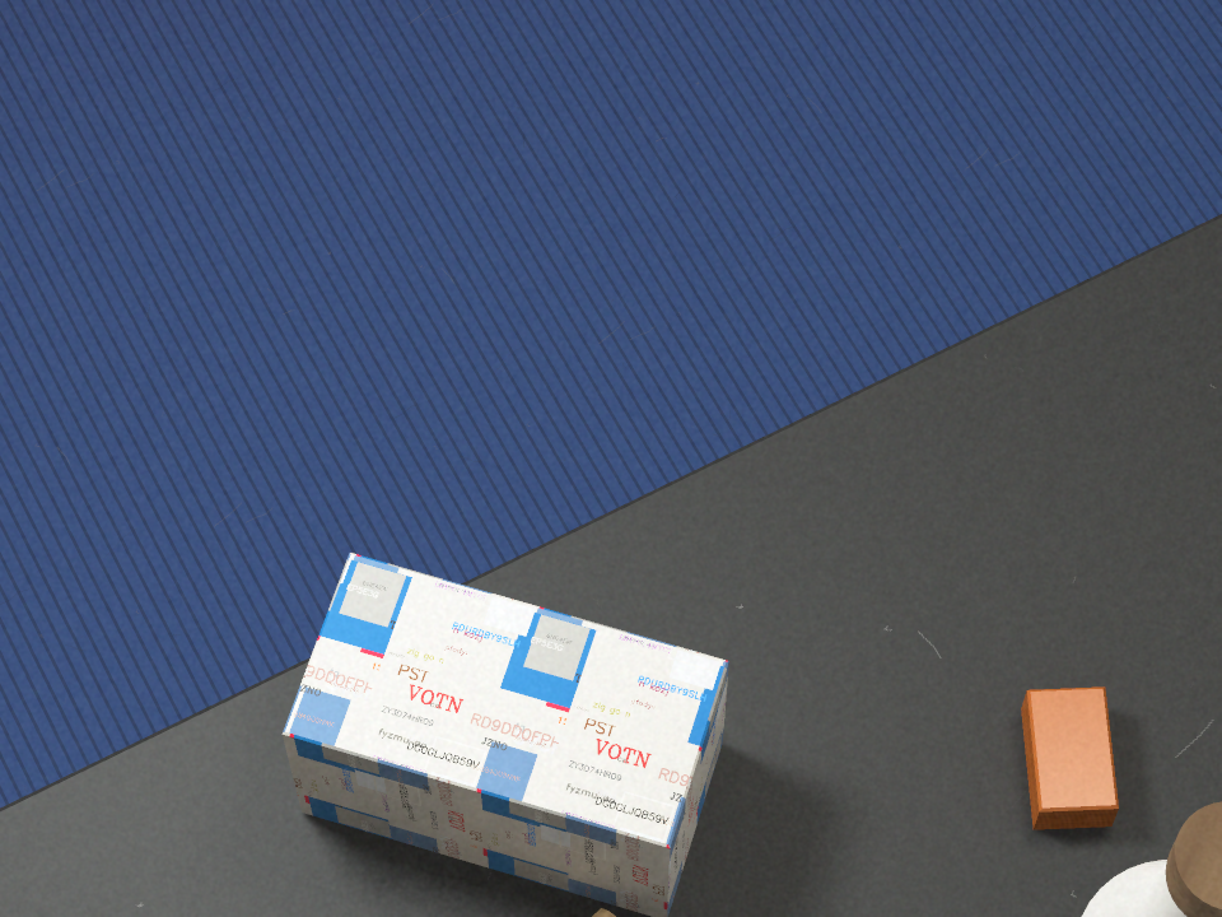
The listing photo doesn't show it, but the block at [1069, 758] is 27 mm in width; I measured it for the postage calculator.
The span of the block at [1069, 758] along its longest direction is 44 mm.
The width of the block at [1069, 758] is 27 mm.
